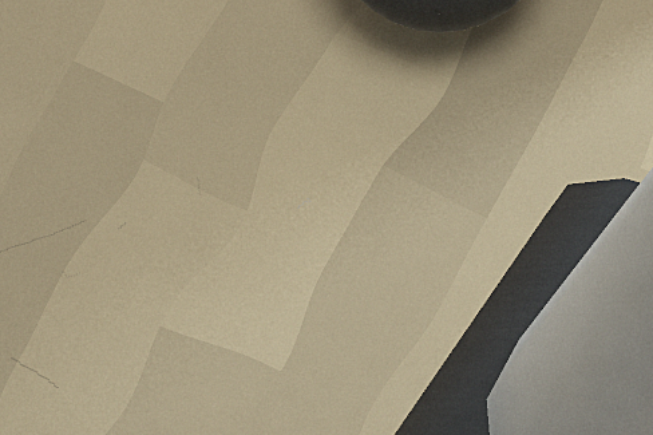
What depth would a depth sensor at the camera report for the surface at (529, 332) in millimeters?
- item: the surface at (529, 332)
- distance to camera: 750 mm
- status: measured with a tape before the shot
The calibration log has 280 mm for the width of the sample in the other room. 750 mm.
